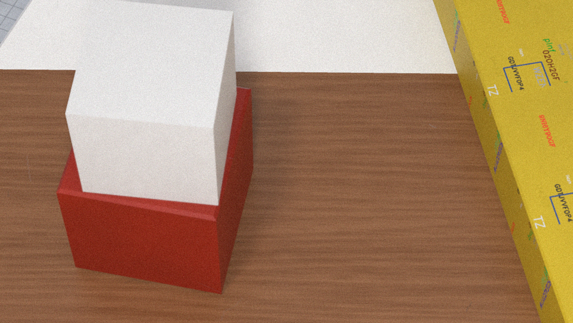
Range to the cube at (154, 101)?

0.396 m

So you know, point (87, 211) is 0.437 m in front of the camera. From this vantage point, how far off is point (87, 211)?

0.437 m

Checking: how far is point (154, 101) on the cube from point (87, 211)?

0.059 m

